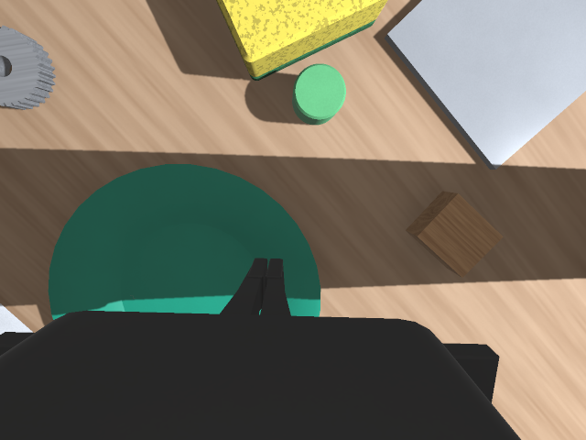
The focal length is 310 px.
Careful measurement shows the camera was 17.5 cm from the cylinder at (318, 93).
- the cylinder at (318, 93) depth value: 17.5 cm
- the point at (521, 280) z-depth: 22.5 cm
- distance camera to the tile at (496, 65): 19.4 cm
